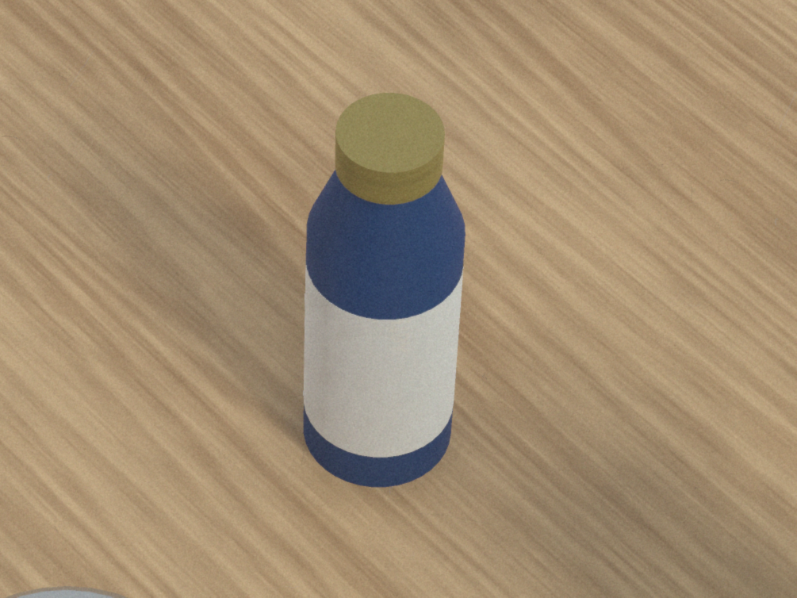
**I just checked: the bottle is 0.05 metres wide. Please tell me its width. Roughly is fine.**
It's 0.05 metres, as stated.

